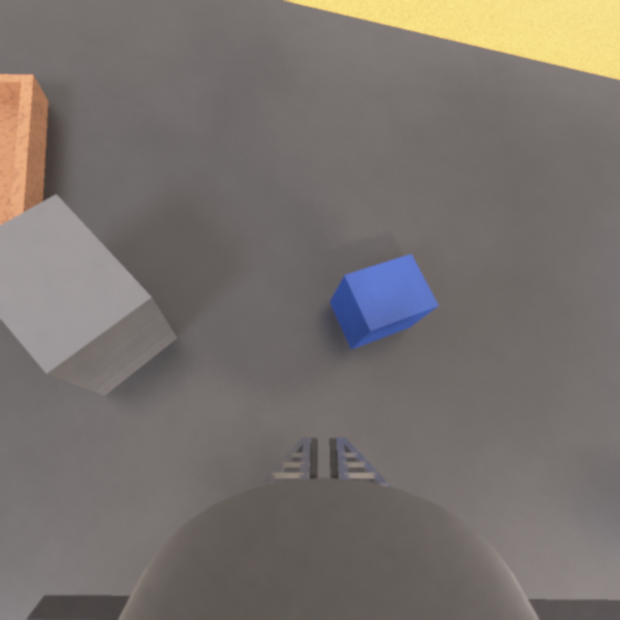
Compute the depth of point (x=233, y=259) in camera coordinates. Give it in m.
0.258 m
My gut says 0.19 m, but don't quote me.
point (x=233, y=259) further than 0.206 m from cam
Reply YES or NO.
YES
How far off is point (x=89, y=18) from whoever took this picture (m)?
0.316 m
